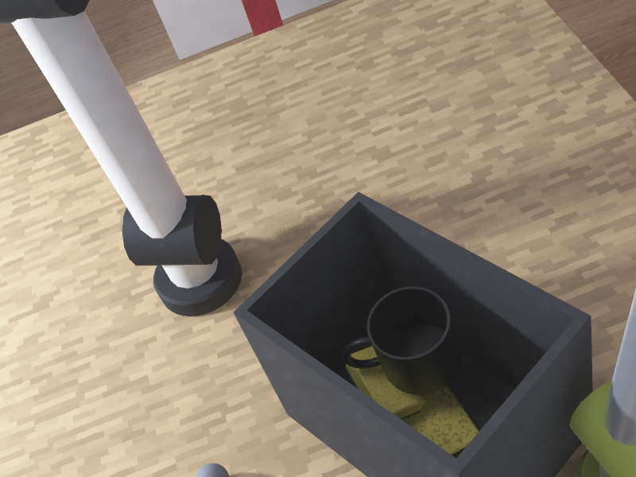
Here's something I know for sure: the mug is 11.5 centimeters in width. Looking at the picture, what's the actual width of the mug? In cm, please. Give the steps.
Actual size ≈ 11.5 cm (given)
Answer: 11.5 cm
